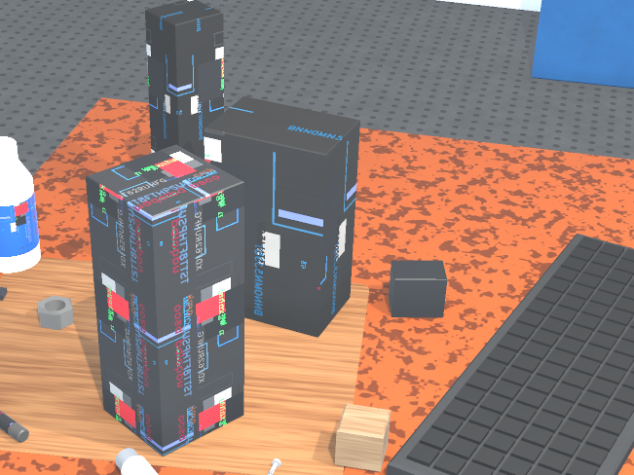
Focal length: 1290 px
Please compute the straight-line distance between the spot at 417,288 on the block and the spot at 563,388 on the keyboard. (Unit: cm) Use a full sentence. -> The segment joining the spot at 417,288 on the block and the spot at 563,388 on the keyboard has a length of 14.8 centimeters.
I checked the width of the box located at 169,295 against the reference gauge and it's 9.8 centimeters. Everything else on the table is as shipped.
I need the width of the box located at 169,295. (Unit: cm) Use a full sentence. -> In reality, the box located at 169,295 is 9.8 centimeters wide.
